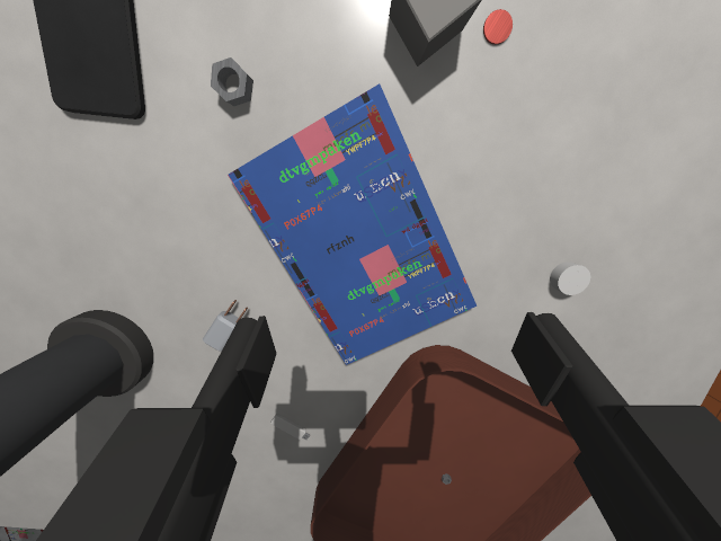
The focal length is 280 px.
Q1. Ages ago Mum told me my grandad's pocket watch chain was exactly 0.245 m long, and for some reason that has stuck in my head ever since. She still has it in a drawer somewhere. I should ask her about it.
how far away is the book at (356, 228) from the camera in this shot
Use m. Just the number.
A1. 0.24

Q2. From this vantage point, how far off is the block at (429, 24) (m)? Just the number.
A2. 0.175

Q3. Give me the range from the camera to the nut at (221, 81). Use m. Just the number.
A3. 0.212

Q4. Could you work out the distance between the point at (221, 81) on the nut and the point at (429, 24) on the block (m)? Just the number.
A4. 0.156

